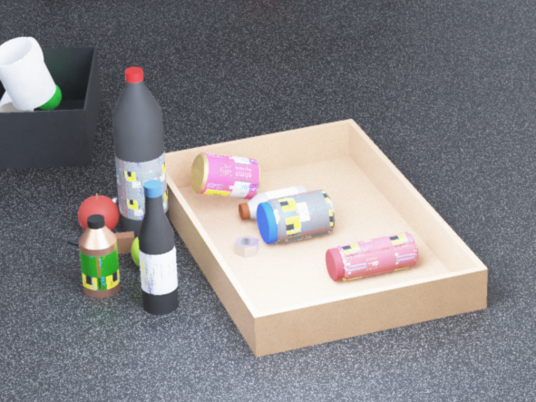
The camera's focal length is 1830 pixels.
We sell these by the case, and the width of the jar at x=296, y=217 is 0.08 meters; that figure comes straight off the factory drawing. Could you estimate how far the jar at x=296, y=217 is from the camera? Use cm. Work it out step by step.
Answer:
True size = 8.0 cm, as given
Endpoints: (291, 195), (300, 239)
Size in the image = √((300 − 291)² + (239 − 195)²) = 45 px
Distance = focal length × true size ÷ size in the image = 1830 × 8.0 ÷ 45 = 325.3 cm
